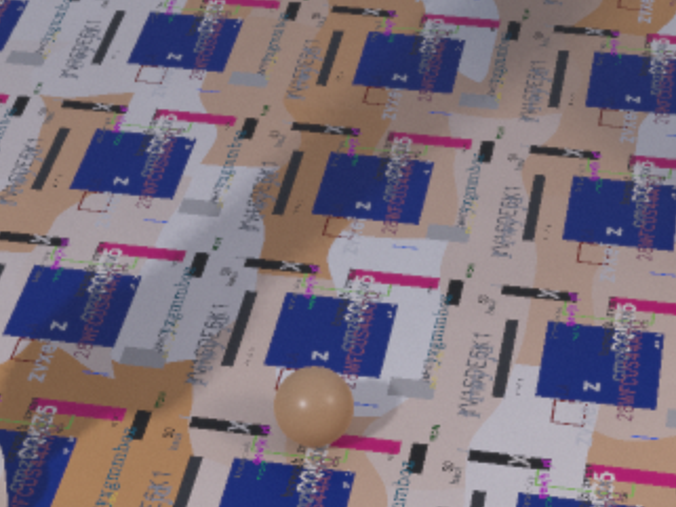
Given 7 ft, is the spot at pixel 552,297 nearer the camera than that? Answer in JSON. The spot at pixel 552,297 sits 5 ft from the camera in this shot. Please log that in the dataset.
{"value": true}

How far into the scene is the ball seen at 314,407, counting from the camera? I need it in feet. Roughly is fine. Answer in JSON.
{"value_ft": 5}

